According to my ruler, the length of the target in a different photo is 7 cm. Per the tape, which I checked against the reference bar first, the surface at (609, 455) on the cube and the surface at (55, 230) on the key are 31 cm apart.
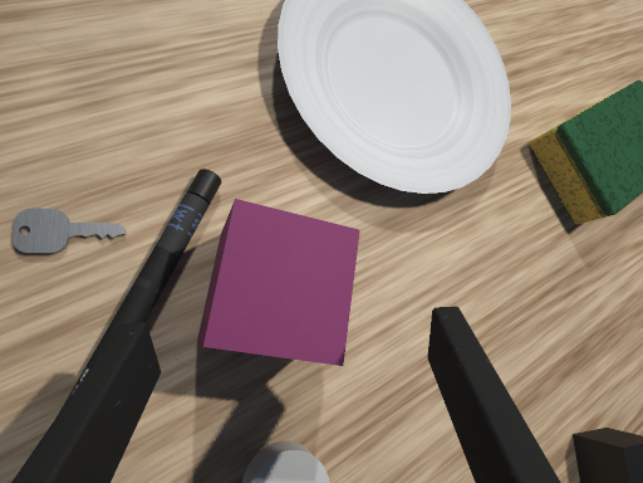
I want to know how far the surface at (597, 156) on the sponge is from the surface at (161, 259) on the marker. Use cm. 27.7 centimetres
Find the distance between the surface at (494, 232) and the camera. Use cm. 25.4 centimetres
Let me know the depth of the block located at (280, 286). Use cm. 14 centimetres
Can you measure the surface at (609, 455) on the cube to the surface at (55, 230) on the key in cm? 31 centimetres
